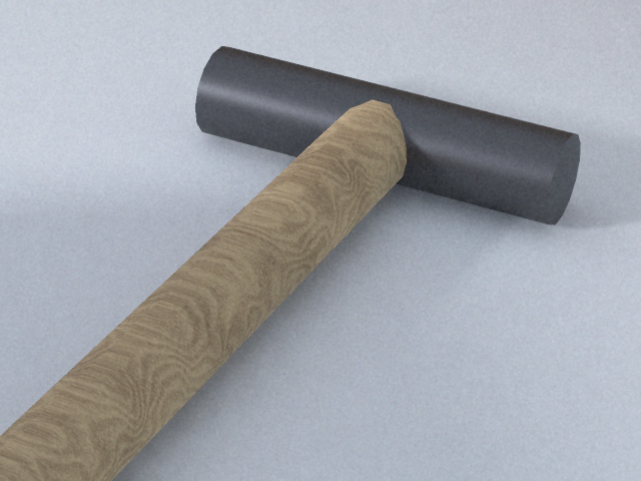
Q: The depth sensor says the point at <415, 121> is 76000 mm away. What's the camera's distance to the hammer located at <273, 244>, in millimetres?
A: 564 mm
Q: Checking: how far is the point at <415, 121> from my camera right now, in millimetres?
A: Roughly 627 mm. The 76000 mm figure must have the wrong number or unit.
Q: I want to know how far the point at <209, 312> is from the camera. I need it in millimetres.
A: 534 mm
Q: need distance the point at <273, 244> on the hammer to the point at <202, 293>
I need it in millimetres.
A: 33 mm
